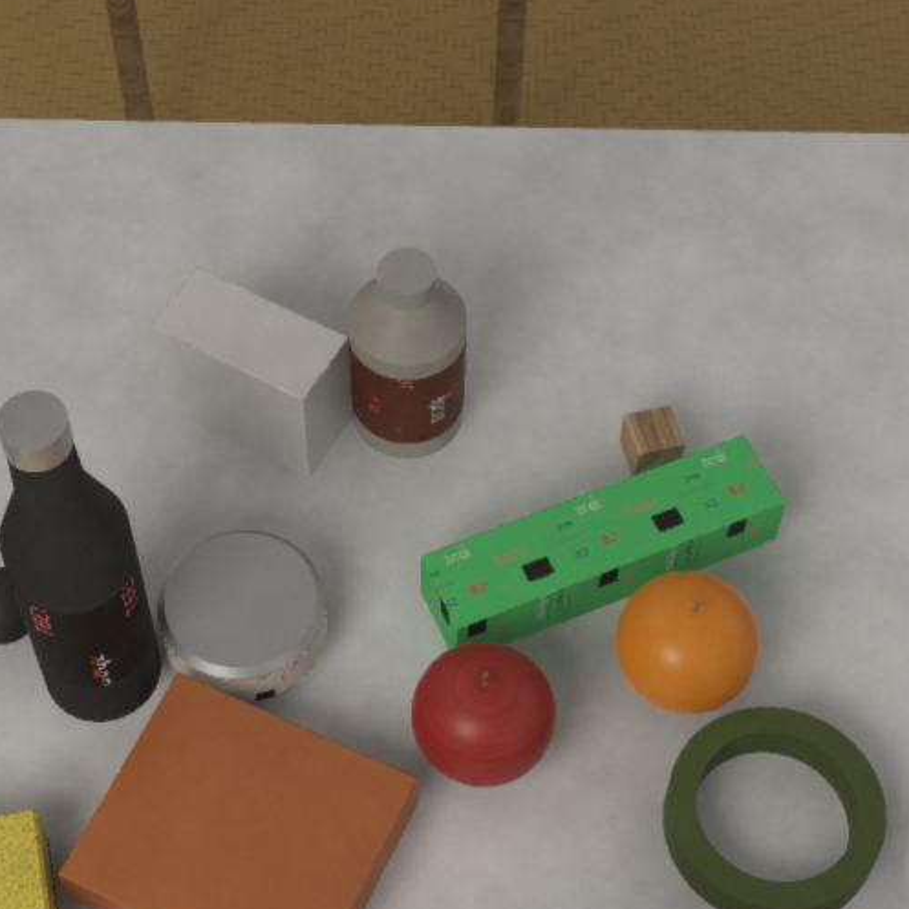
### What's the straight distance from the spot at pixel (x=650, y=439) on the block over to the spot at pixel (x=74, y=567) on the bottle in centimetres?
33.6

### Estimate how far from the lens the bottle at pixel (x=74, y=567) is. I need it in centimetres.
90.6

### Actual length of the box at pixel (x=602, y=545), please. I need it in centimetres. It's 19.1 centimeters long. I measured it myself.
19.1

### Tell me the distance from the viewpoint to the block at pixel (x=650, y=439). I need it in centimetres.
108.4

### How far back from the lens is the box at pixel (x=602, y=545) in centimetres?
103.4

